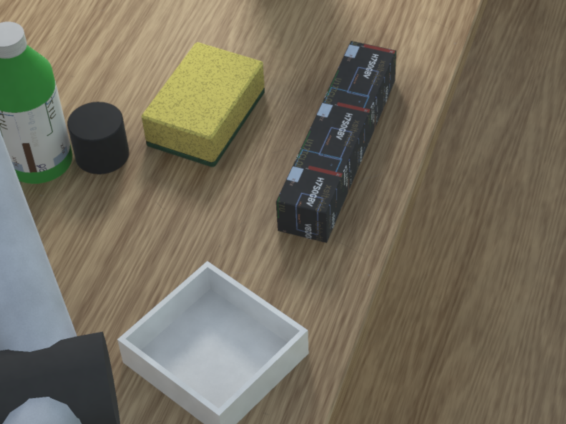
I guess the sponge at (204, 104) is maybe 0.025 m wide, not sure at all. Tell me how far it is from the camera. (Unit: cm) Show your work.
True span: about 7.9 cm
Edge pixels: (168, 79), (240, 127)
Span in pixels = sqrt((240 - 168)^2 + (127 - 79)^2) = 87 px
Focal length: about 1270 px
Depth = focal length * true span / span in pixels = 1270 * 7.9 / 87 = 115.3 cm
